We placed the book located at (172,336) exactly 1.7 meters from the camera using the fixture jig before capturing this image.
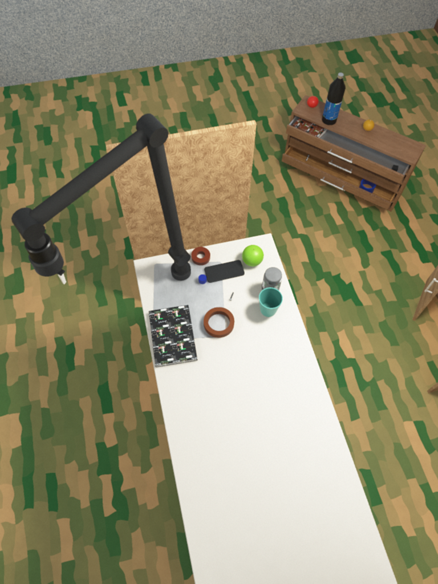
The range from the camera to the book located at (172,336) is 1.7 meters.
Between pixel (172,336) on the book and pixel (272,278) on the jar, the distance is 0.4 meters.
